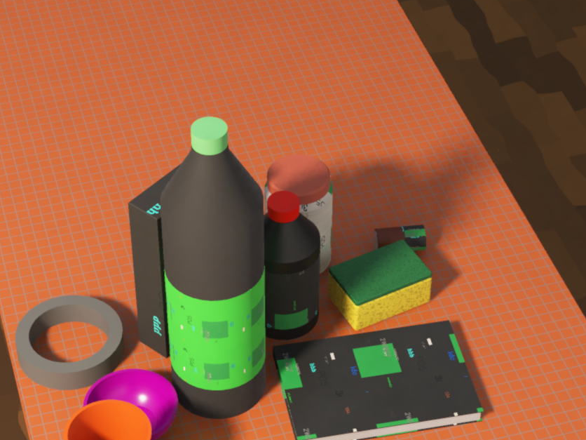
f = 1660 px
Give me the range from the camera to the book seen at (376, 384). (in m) 1.55 m.
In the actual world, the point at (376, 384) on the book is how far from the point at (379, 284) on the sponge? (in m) 0.11 m.
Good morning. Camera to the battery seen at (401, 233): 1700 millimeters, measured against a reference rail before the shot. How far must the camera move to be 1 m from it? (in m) 0.7 m.
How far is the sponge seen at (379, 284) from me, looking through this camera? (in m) 1.62 m.
